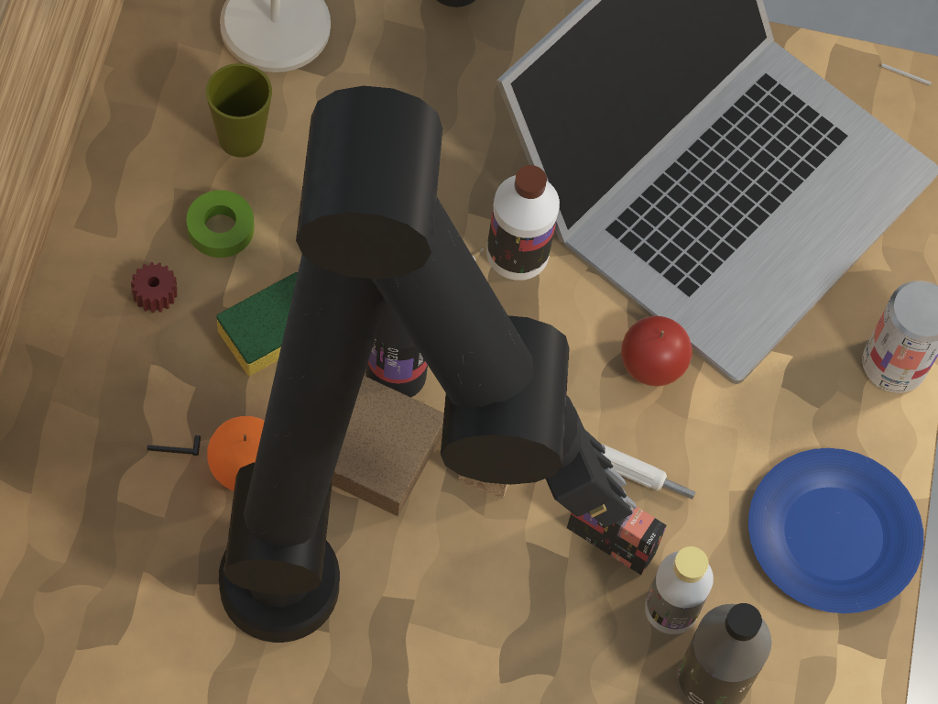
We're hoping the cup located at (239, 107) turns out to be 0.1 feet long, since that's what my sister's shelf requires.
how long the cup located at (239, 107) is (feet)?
0.3
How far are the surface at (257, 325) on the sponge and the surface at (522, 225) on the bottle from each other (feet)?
0.9
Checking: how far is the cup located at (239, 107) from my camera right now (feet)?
7.6
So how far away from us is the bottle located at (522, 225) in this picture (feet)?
7.1
